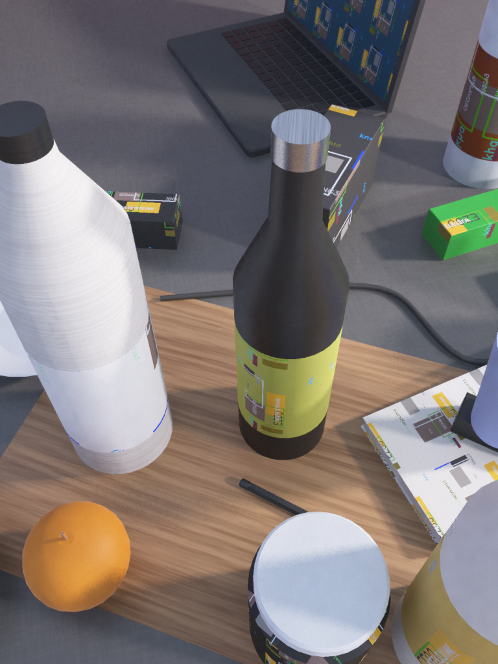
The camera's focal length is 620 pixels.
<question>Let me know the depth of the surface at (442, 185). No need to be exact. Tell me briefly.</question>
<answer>Maybe 75 cm.</answer>
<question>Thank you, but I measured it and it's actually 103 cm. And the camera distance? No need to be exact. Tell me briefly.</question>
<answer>Depth: 103 cm.</answer>
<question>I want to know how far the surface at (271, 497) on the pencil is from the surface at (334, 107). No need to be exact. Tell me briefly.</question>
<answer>60 cm</answer>
